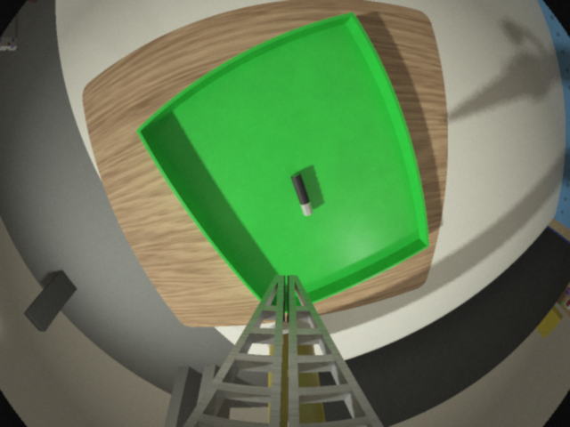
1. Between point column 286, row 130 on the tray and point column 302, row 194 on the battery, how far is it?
0.064m
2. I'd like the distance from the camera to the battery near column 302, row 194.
0.204m
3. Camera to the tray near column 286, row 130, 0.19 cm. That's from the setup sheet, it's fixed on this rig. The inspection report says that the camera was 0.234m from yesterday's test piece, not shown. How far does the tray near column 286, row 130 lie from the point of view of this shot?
I think there's been a mix-up: it looks like 0.187m, not 0.19 cm.
